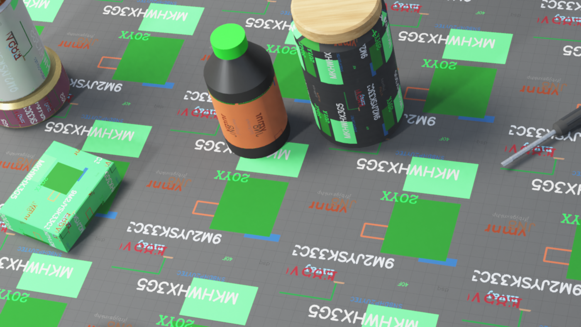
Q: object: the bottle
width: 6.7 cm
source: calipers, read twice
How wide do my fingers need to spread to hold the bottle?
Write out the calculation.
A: Physical size = 6.7 cm (from the question)
So the width is 6.7 cm.
